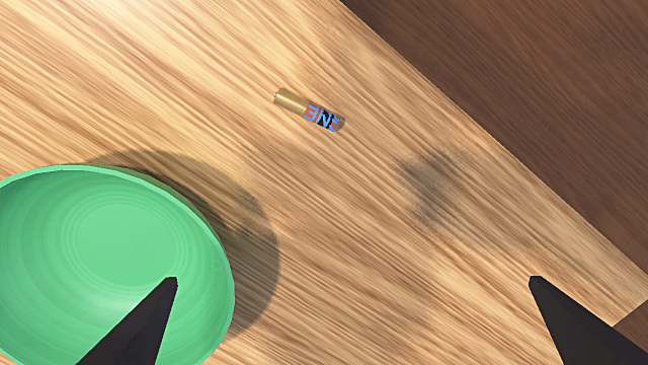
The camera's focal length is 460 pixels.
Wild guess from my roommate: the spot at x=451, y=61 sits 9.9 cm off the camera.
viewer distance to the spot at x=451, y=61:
107.1 cm.
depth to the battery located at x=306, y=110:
29.3 cm.
